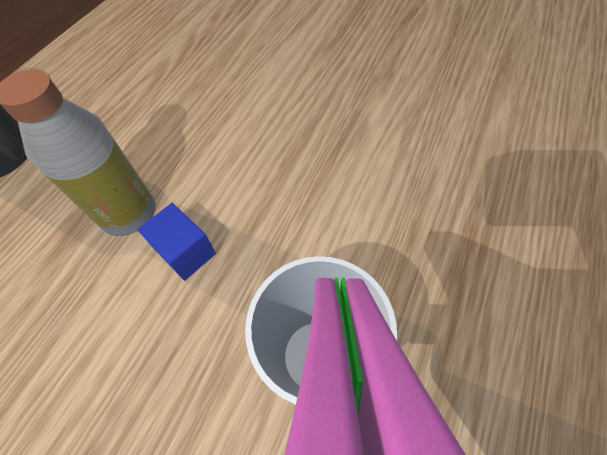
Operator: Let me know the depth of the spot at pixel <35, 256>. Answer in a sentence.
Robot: That's 11.9 inches.
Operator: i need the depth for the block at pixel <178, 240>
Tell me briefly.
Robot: 10.4 inches or so.
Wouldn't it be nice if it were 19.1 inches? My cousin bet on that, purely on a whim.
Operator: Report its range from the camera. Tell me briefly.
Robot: Approximately 10.4 inches.
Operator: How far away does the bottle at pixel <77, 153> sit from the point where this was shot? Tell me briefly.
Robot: Around 9 inches.
